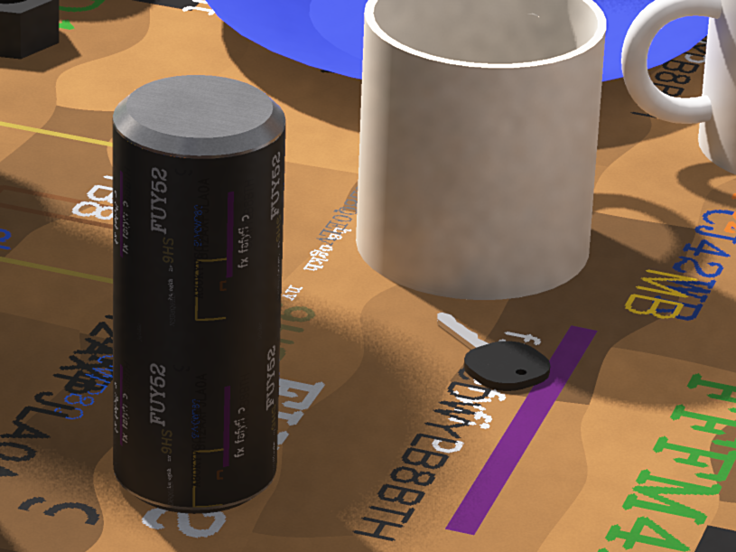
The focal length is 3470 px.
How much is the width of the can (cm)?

5.2 centimeters

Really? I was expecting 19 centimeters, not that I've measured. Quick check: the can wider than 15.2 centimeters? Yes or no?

no

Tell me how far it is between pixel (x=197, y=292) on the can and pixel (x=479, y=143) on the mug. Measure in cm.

18.1 centimeters

